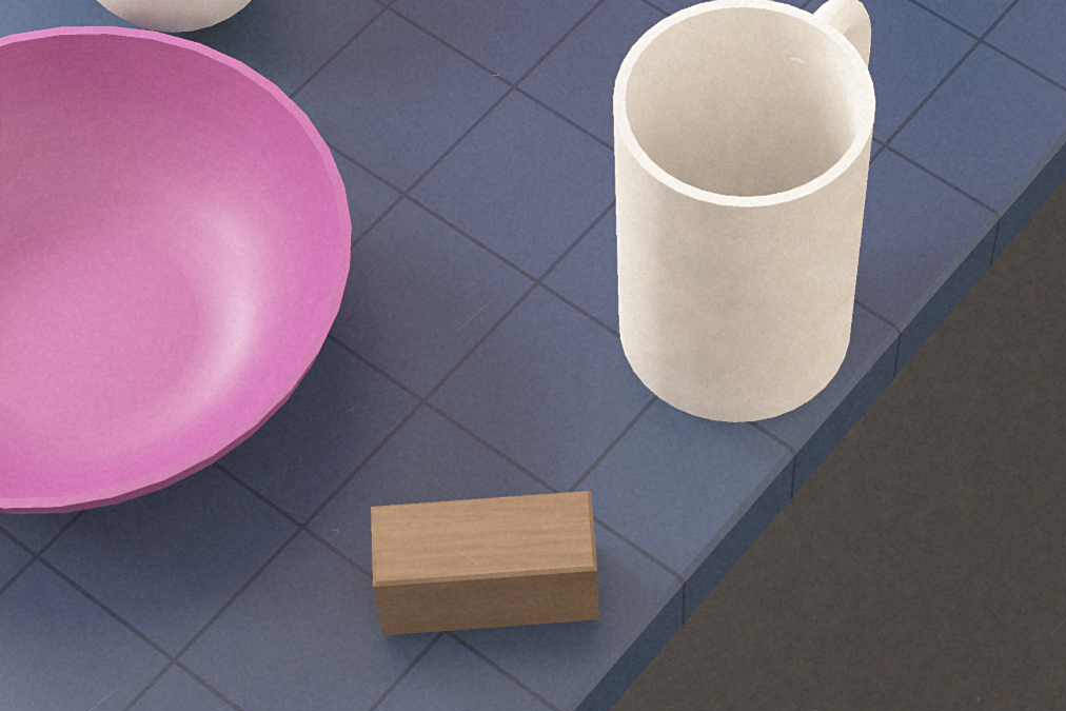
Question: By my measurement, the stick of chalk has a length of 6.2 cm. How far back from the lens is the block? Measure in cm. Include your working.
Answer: Physical size ≈ 6.0 cm
Opposite edges: (373, 571), (595, 555)
Apparent size = √((595 - 373)² + (571 - 555)²) = 223 px
Focal length ≈ 2650 px
Depth = focal length × physical size / apparent size = 2650 × 6.0 / 223 = 71.3 cm
